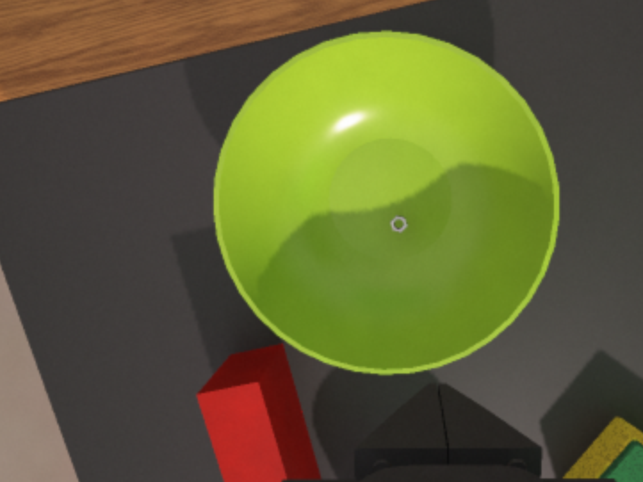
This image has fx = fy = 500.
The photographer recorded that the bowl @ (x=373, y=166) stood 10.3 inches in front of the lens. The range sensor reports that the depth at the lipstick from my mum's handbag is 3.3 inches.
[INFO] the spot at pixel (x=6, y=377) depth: 16.2 inches
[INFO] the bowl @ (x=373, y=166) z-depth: 10.3 inches
